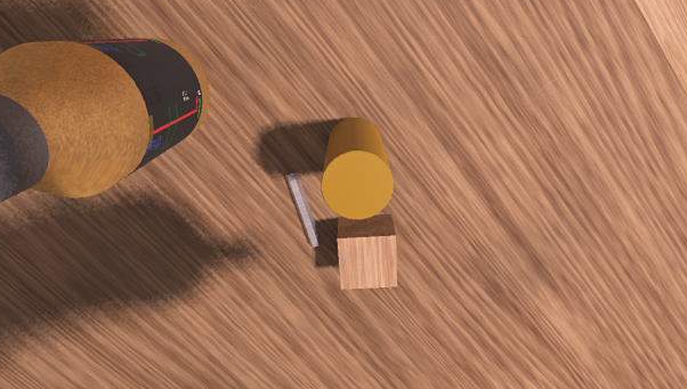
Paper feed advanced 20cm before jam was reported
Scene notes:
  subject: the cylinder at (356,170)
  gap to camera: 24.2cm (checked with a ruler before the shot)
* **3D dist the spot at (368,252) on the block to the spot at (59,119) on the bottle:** 20.4cm
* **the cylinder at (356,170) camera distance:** 24.2cm
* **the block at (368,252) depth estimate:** 32.3cm
